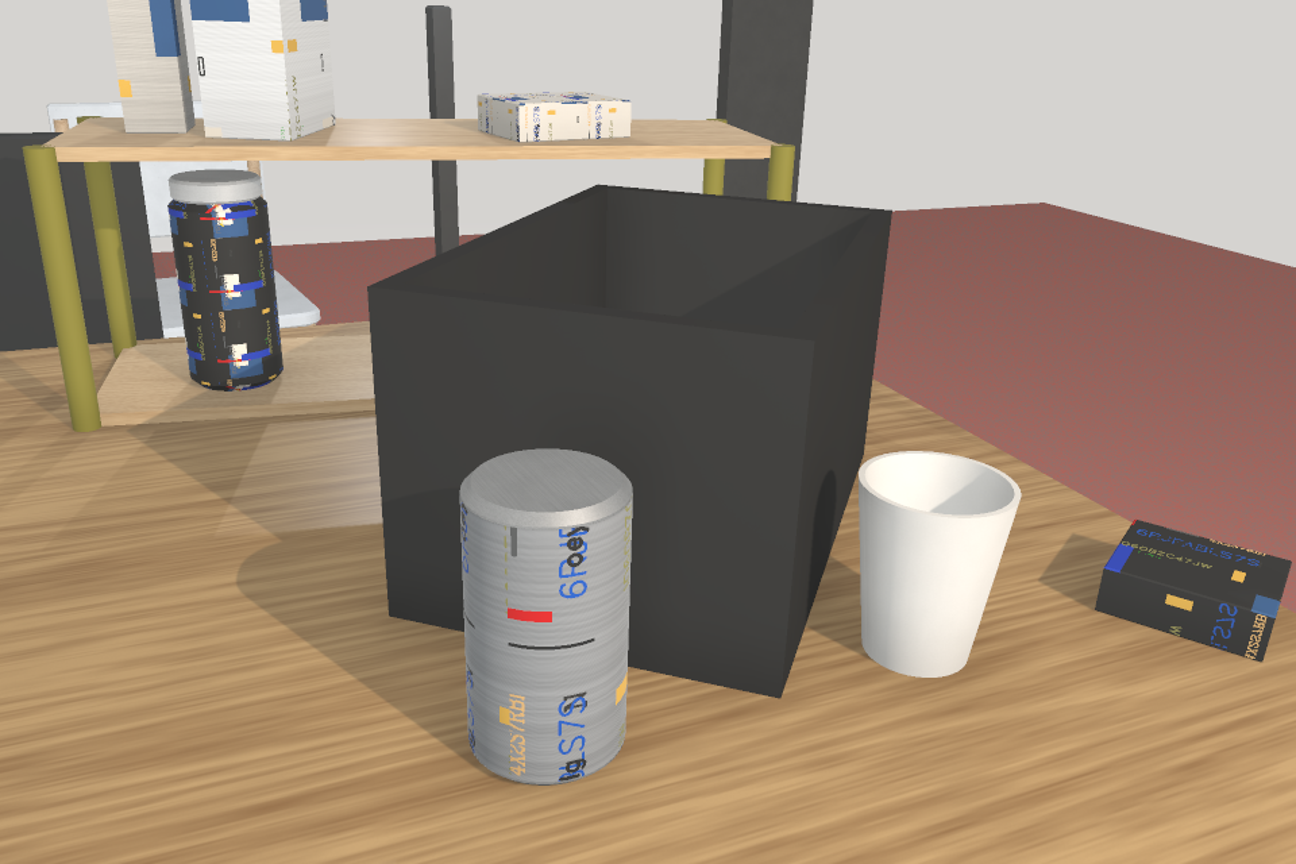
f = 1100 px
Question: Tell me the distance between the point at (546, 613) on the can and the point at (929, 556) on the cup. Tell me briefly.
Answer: Straight line: 181 mm.

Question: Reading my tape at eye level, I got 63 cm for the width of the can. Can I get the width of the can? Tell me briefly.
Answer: It looks closer to 63 mm, so I'd double-check that 63 cm.

